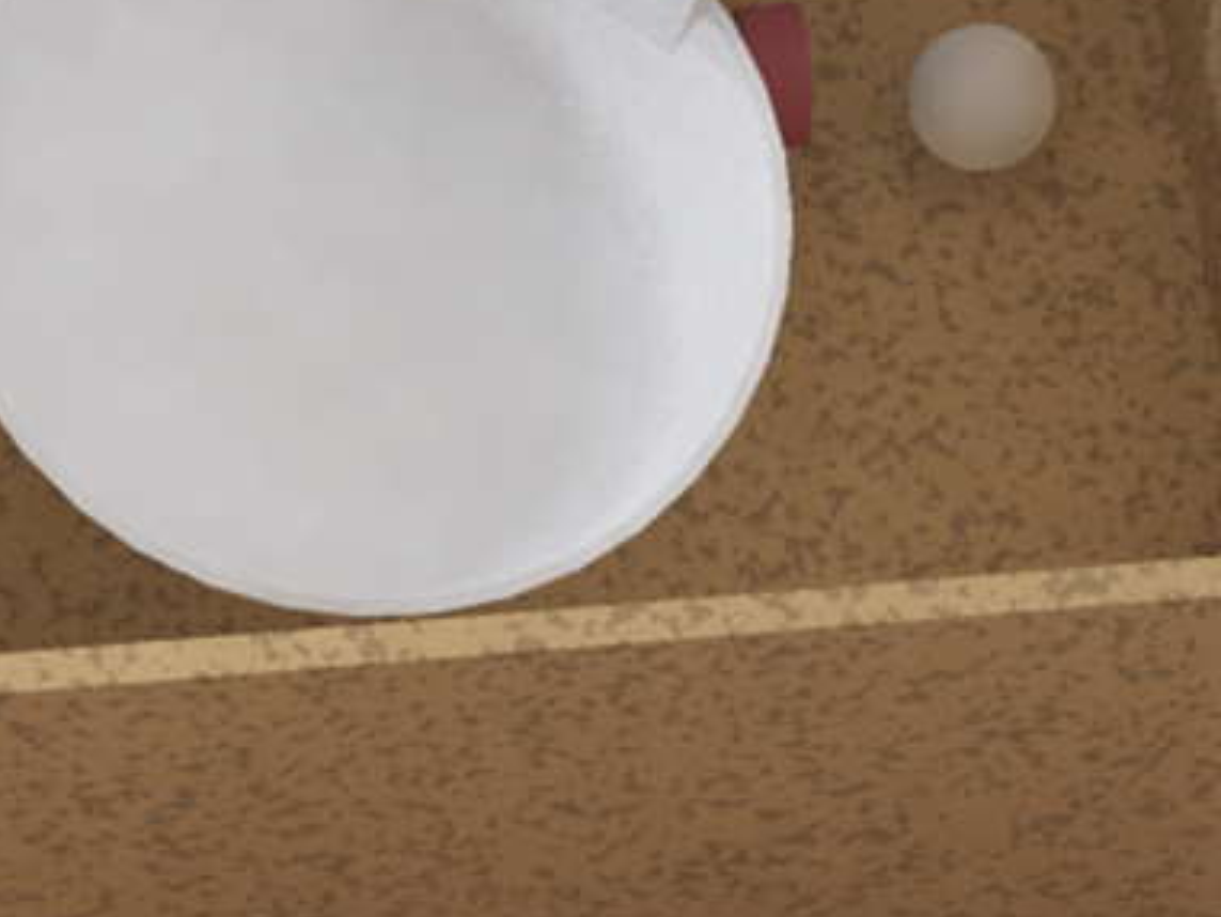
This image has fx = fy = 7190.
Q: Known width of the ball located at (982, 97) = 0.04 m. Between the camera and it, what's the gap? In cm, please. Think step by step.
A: Physical size = 4.0 cm (as stated)
Edge pixels: (908, 96), (1052, 96)
Apparent size = 1052 − 908 = 144 px
Distance from the camera = focal length × physical size / apparent size = 7190 × 4.0 / 144 = 199.7 cm
